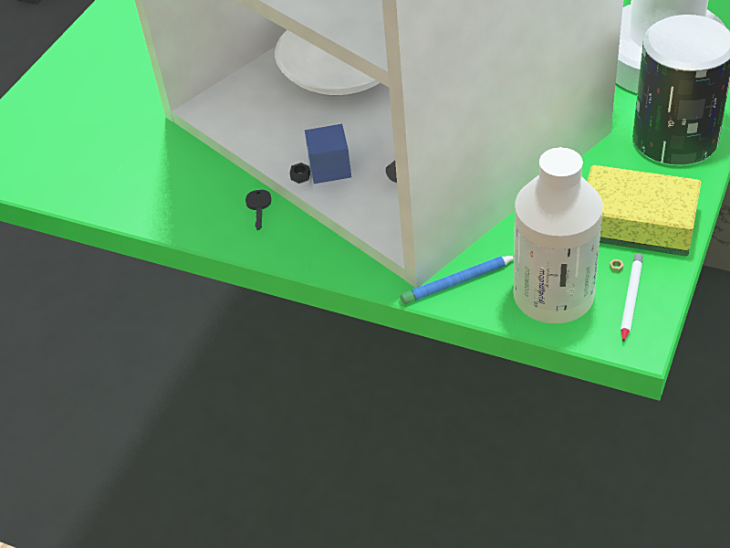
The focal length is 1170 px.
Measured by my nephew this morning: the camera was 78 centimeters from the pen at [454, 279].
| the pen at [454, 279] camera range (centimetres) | 78 |
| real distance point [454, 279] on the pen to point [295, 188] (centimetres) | 15 |
